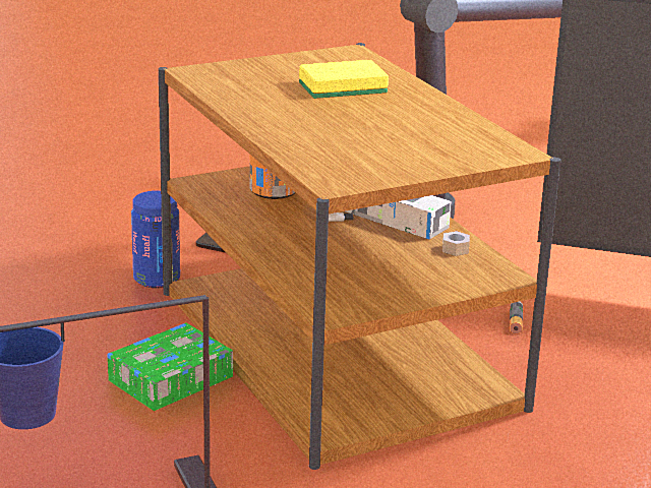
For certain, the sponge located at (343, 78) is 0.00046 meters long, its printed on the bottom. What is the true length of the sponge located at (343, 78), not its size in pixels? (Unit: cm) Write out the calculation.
0.00046 meters can't be right, so I'll go by the picture.
Distance: about 175.4 cm
Edge pixels: (299, 82), (387, 75)
Size in pixels = sqrt((387 - 299)^2 + (82 - 75)^2) = 88 px
Focal length: about 1380 px
Real size = distance * size in pixels / focal length = 175.4 * 88 / 1380 = 11.2 cm
